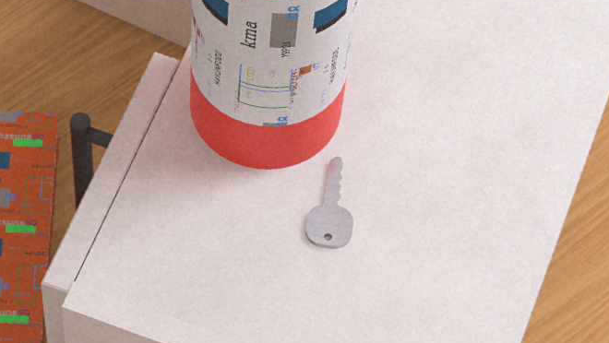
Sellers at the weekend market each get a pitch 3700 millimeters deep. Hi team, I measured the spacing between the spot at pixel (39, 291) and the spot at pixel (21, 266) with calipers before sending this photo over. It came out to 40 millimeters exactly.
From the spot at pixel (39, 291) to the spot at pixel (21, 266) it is 40 millimeters.
